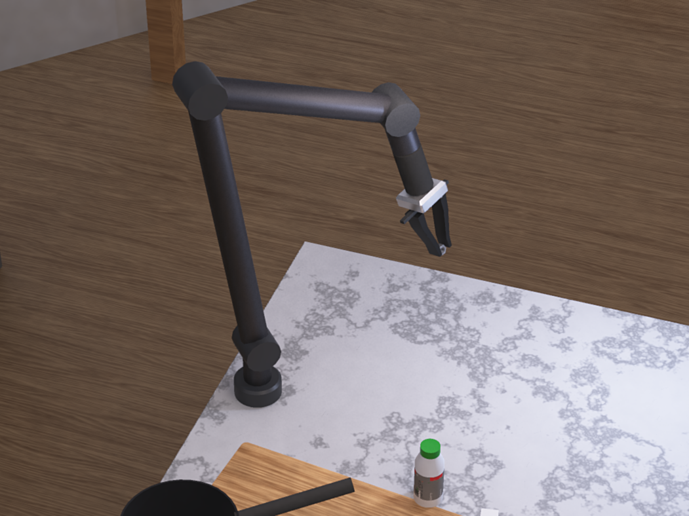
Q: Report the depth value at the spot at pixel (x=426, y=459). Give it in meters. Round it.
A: 2.6 meters.
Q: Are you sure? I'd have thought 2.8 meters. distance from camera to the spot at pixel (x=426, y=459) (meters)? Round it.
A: 2.6 meters.
